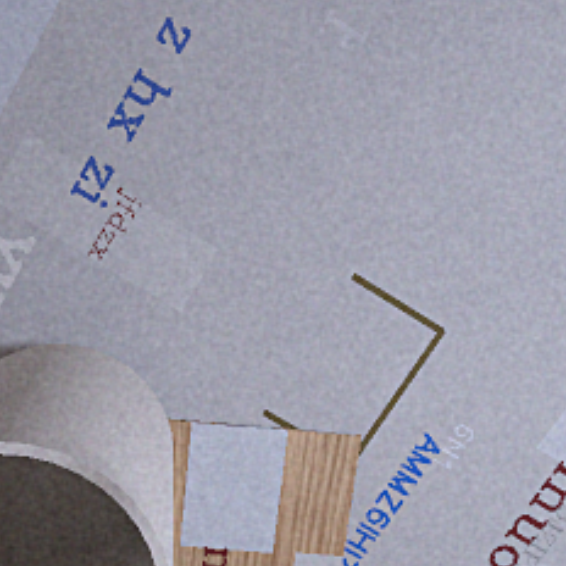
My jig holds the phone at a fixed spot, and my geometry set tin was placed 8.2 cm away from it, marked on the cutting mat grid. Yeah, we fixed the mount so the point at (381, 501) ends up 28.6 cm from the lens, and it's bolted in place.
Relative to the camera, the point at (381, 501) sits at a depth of 28.6 cm.
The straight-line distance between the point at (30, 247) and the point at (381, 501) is 13.4 cm.
